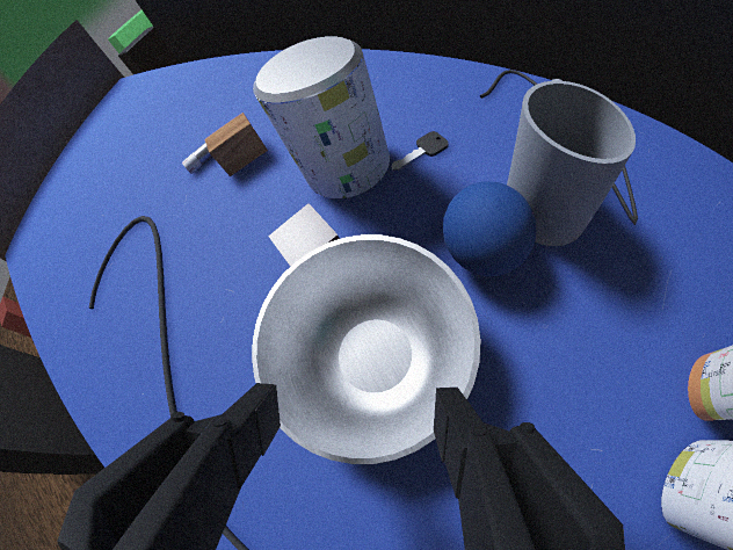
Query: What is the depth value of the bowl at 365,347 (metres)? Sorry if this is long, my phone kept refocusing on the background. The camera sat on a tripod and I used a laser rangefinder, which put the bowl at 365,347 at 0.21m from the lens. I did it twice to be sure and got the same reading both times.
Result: 0.21m from the camera.
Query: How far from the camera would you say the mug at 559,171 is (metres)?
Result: 0.147m.
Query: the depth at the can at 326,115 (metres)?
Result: 0.181m from the camera.
